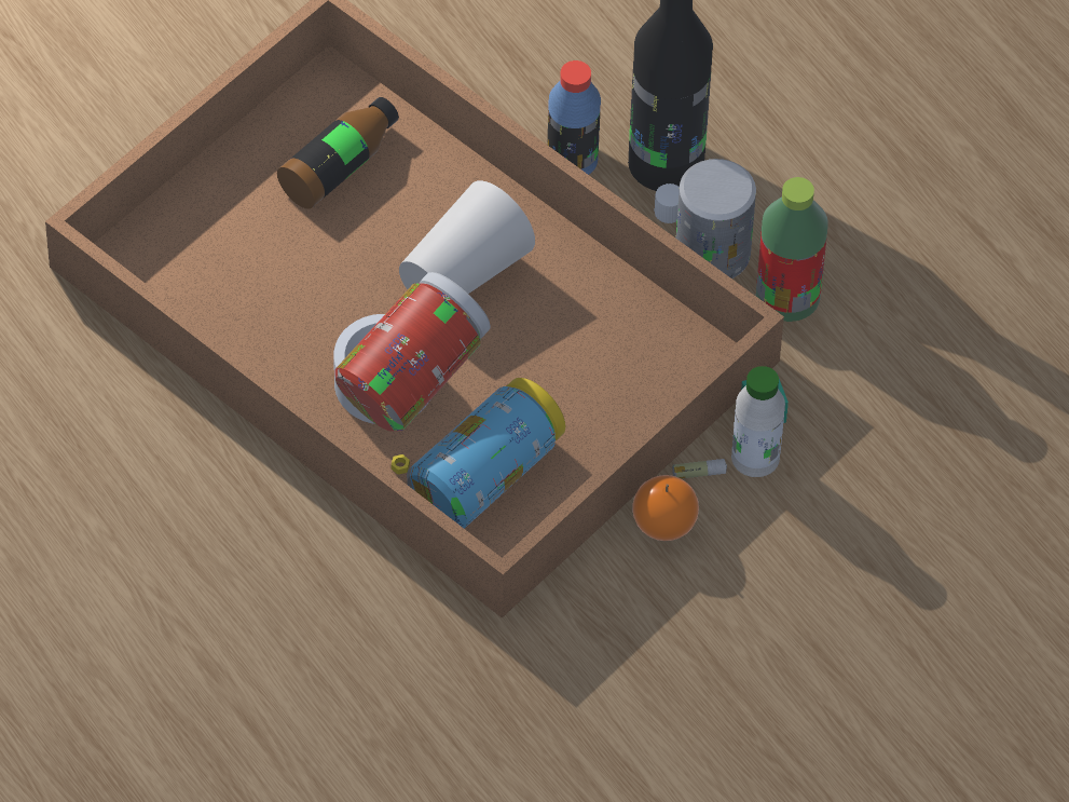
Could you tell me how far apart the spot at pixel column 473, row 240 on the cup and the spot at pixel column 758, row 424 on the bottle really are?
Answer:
35 cm.
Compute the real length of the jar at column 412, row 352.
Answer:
15 cm.
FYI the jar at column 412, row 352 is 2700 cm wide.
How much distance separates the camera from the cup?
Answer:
520 cm.
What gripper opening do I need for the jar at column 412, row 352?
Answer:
It looks closer to 9 cm, so I'd double-check that 2700 cm.
